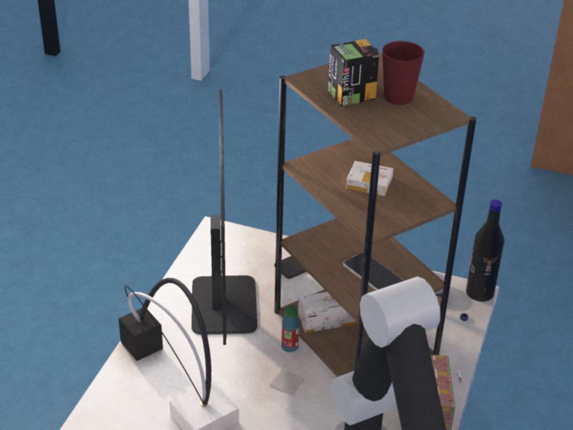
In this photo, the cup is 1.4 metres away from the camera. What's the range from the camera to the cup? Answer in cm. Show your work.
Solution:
Distance ≈ 140.0 cm (from the question)
There's nothing to calculate: the depth is 140.0 cm.
